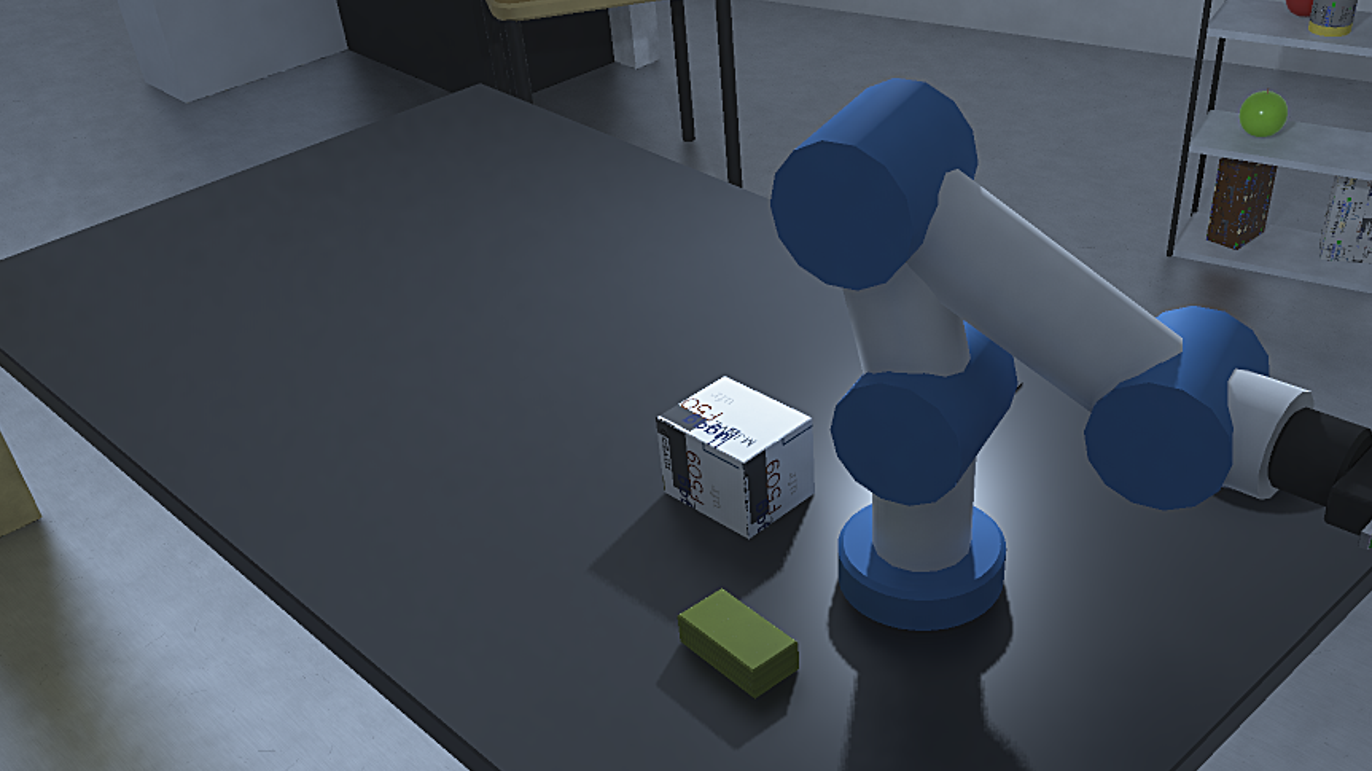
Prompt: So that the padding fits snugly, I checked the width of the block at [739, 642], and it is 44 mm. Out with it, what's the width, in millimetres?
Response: 44 mm.

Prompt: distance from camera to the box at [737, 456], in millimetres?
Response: 973 mm.

